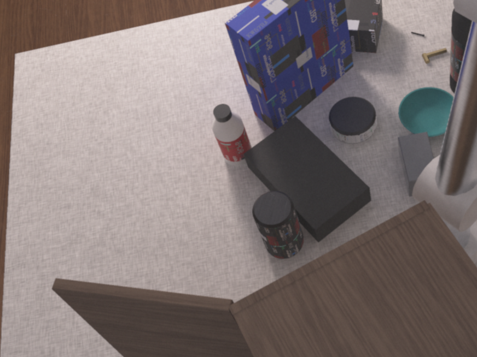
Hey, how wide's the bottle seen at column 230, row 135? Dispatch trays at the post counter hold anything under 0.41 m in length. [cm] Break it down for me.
Distance from the camera ~ 133.9 cm
Opposite edges: (216, 139), (244, 129)
Apparent size = sqrt((244 - 216)**2 + (139 - 129)**2) = 30 px
Focal length ~ 780 px
Real size = distance from the camera * apparent size / focal length = 133.9 * 30 / 780 = 5.2 cm
